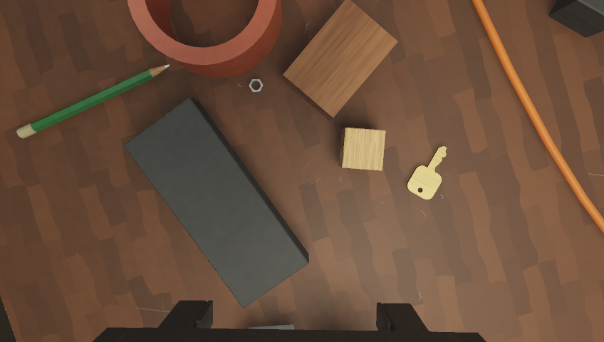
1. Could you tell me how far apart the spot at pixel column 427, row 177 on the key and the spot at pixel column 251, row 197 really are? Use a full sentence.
The Euclidean distance from the spot at pixel column 427, row 177 on the key to the spot at pixel column 251, row 197 measures 13.6 cm.
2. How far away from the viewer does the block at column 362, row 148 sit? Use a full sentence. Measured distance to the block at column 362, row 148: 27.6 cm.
The camera sees the block at column 362, row 148 at a depth of 27.6 cm.
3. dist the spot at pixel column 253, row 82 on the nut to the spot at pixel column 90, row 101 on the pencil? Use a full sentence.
A string stretched from the spot at pixel column 253, row 82 on the nut to the spot at pixel column 90, row 101 on the pencil would measure 12.5 cm.
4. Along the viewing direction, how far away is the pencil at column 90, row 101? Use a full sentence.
The pencil at column 90, row 101 has a depth from the camera of 29.7 cm.
